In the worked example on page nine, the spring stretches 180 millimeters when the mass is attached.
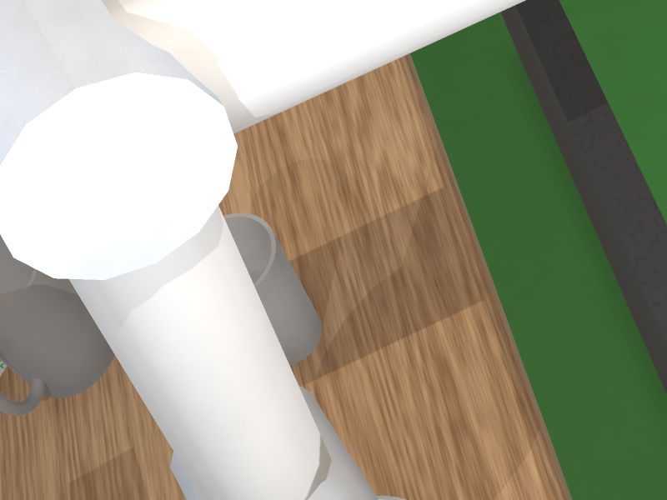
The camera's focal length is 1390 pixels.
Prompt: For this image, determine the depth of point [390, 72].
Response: 1066 millimeters

